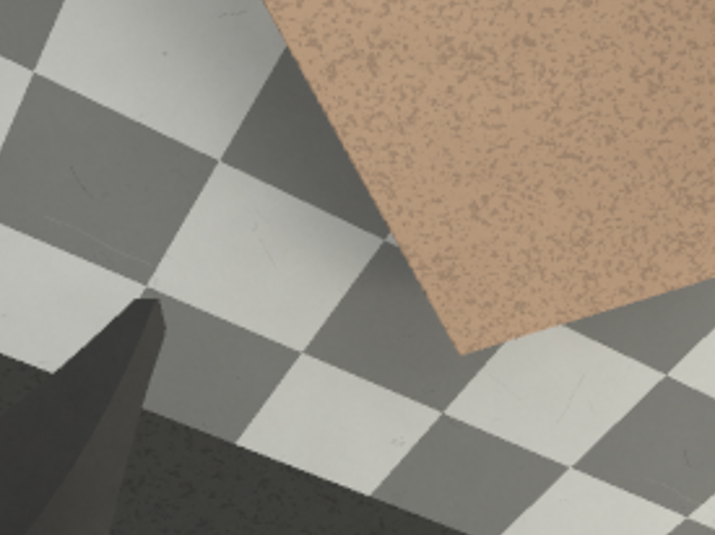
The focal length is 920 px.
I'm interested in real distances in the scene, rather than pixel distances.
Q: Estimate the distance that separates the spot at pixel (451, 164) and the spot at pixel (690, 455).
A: 18.2 centimeters
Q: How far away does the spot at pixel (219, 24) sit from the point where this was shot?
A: 25.7 centimeters
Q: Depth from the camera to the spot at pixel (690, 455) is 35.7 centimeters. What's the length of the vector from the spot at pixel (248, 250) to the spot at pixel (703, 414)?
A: 17.9 centimeters
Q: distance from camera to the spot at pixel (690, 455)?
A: 35.7 centimeters
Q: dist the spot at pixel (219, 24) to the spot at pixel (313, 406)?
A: 15.4 centimeters
